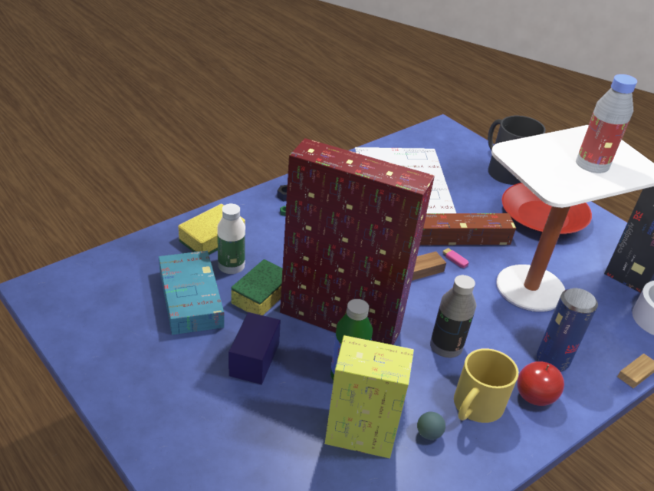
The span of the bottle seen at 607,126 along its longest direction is 14.1 centimeters.
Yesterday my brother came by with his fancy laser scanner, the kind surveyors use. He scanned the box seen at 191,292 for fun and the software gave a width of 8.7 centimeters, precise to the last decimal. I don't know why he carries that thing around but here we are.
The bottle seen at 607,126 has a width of 5 centimeters.
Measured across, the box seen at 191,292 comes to 8.7 centimeters.
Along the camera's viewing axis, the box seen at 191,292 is 121.5 centimeters out.
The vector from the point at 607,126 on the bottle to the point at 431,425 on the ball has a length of 49.2 centimeters.
